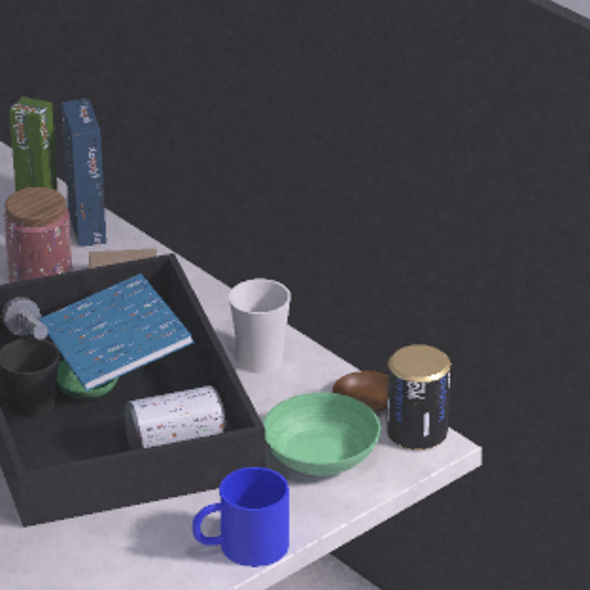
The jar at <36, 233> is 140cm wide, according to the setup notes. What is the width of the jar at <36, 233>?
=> 140cm can't be right. It looks like about 8cm.
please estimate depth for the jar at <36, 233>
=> around 339cm
